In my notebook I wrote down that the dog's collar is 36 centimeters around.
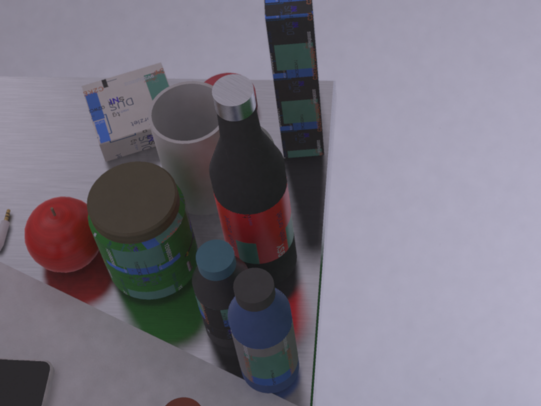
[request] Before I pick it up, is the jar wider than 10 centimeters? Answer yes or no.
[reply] No
